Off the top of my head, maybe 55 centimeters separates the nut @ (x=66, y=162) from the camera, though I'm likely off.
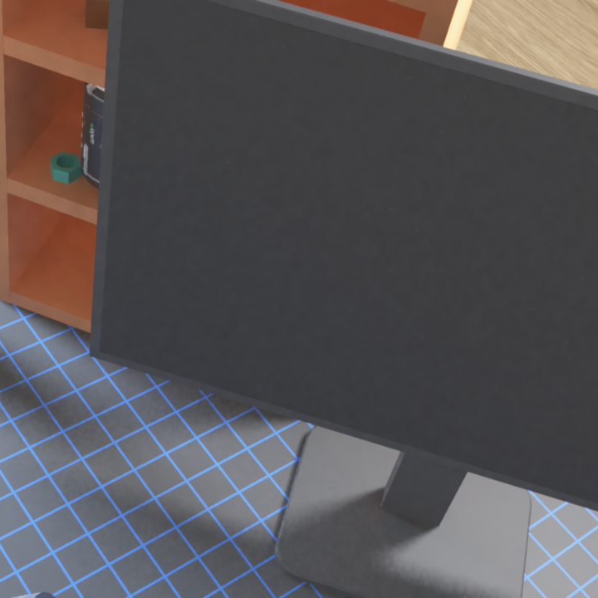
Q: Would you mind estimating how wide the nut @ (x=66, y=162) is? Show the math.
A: Depth ~ 99.5 cm
Opposite edges: (50, 167), (80, 167)
Size in pixels = 80 - 50 = 30 px
Focal length ~ 1110 px
Actual size = depth * size in pixels / focal length = 99.5 * 30 / 1110 = 2.7 cm
